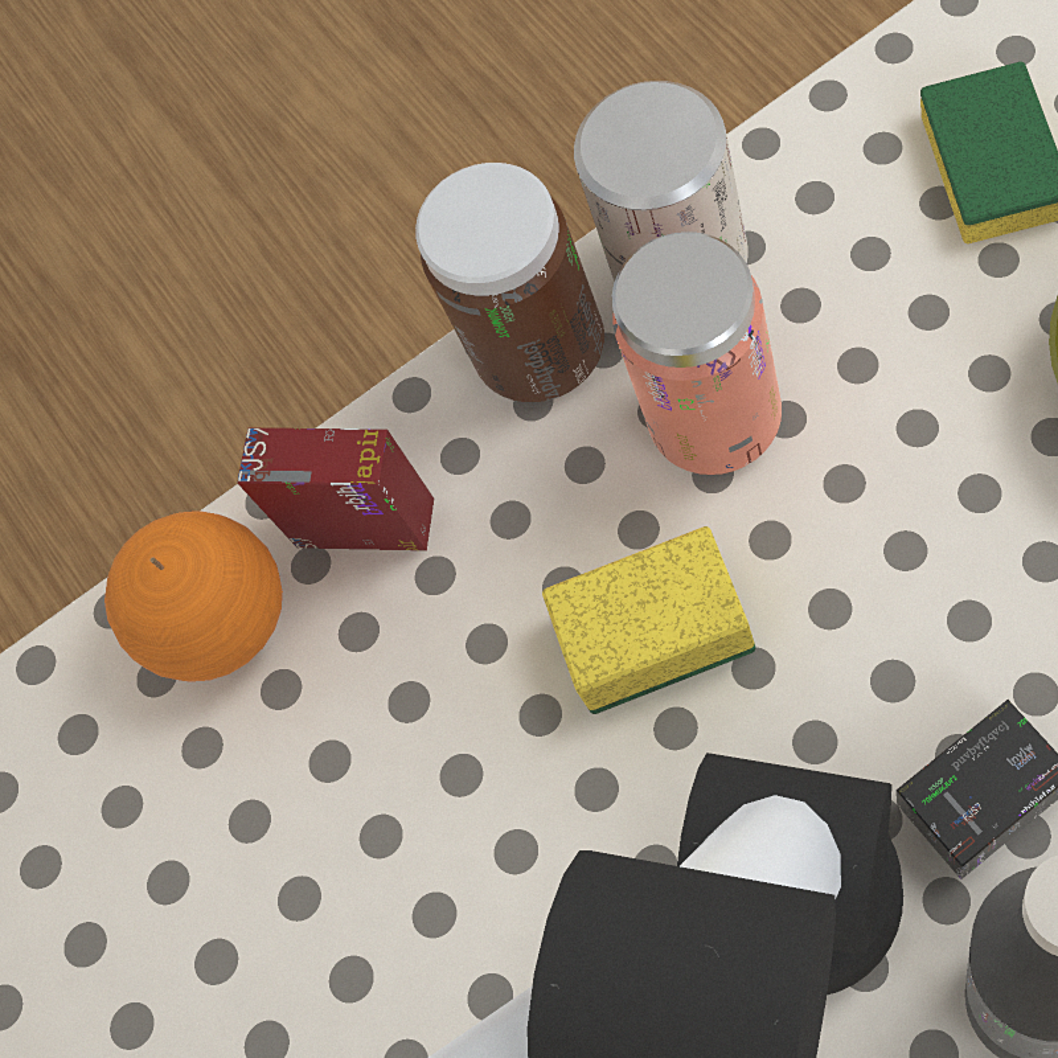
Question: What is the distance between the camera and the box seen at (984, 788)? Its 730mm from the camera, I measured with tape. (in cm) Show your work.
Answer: Distance = 73.0 cm, as given
So the depth is 73.0 cm.
